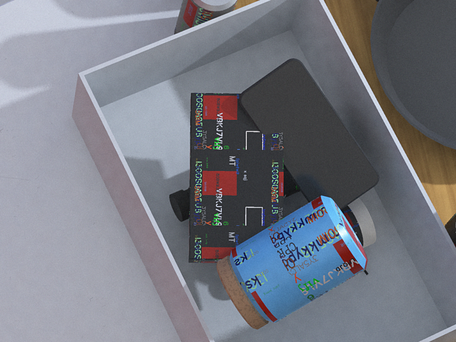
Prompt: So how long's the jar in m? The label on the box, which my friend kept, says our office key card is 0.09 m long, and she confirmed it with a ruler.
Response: roughly 0.13 m

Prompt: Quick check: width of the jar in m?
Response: roughly 0.08 m

